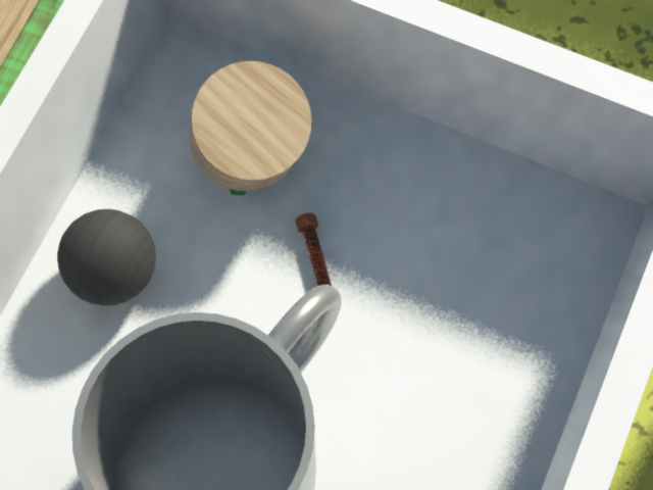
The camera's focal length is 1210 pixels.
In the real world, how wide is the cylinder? About 48 millimeters.
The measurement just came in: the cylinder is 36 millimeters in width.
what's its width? 36 millimeters.
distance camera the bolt About 381 millimeters.
